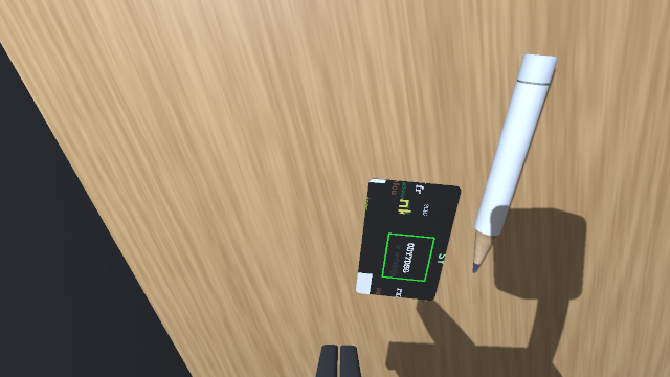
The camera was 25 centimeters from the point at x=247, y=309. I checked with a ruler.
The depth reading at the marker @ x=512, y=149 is 17 centimeters.
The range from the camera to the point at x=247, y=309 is 25 centimeters.
